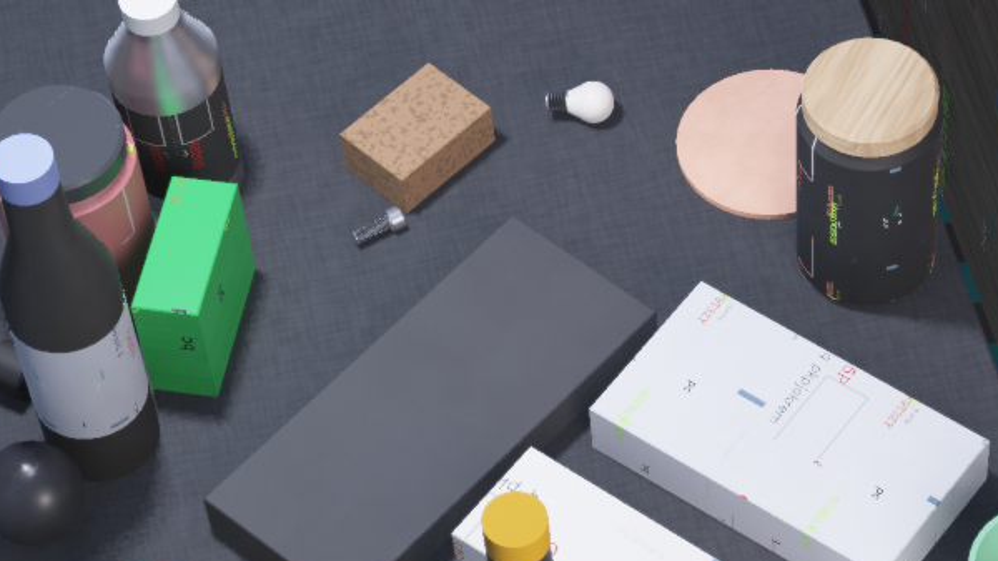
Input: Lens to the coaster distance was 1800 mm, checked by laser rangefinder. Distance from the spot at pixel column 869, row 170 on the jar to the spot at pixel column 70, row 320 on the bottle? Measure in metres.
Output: 0.38
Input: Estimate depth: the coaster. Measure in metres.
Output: 1.8
